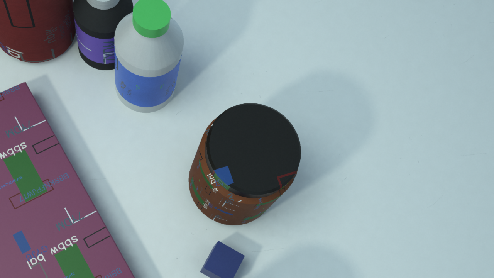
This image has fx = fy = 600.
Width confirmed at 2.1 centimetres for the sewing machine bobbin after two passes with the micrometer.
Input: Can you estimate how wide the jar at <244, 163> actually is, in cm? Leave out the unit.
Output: 8.2
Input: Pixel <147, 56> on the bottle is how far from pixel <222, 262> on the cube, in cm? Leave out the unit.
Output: 19
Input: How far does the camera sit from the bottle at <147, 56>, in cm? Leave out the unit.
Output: 49.9
